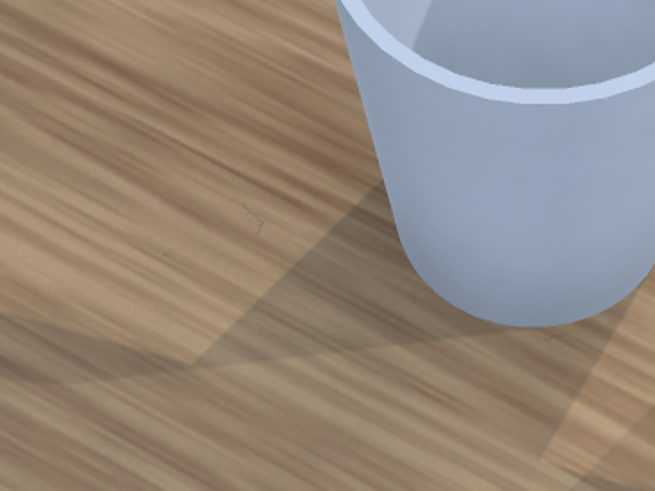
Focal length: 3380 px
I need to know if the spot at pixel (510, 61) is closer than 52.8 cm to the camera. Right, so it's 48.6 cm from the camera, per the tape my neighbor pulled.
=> yes
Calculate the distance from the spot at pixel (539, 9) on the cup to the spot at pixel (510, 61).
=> 1.2 cm
